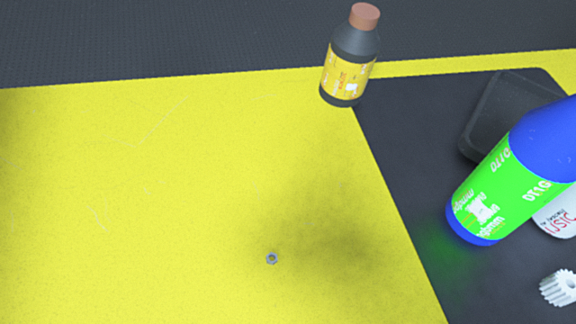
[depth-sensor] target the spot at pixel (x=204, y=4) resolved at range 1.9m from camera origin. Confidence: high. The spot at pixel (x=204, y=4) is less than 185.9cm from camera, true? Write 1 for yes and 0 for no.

0

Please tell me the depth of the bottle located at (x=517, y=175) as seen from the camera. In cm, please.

33cm

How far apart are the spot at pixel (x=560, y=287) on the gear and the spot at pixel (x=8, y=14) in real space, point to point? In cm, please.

207.9cm

